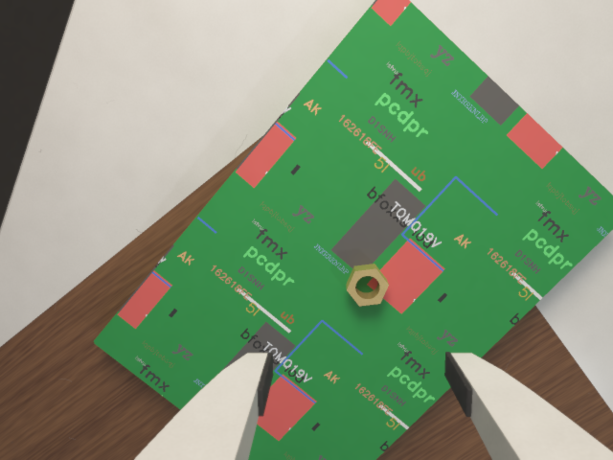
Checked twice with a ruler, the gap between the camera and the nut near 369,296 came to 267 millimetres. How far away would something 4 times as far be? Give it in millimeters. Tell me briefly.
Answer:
It works out to 1068 millimetres.
